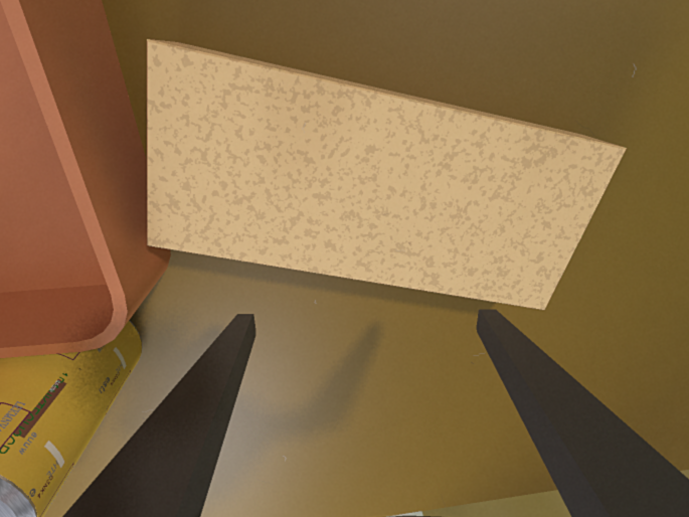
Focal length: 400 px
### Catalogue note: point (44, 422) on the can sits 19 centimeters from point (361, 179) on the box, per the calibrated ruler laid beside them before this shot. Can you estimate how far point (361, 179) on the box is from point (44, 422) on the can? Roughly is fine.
19 centimeters

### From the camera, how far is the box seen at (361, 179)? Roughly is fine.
20 centimeters

